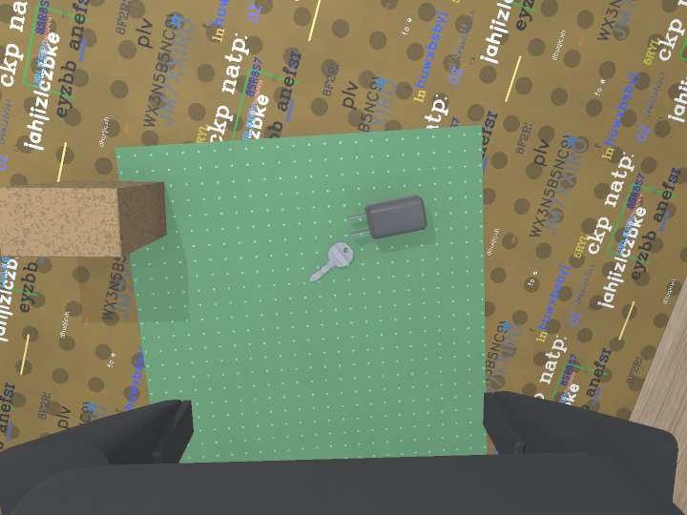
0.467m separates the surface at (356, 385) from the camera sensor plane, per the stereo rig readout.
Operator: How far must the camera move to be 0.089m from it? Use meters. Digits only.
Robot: 0.378
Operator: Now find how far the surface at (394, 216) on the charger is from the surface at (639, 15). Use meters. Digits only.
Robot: 0.251
